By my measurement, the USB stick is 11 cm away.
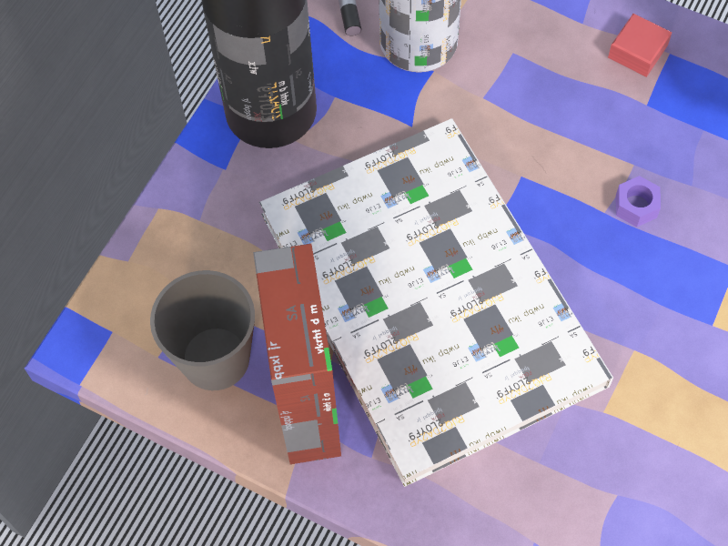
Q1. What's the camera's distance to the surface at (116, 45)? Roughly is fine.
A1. 153 cm

